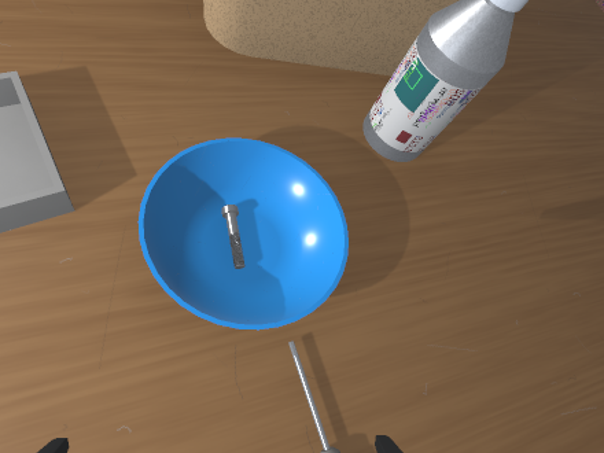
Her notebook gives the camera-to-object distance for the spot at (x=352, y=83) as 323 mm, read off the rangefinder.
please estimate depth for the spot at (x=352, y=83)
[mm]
323 mm
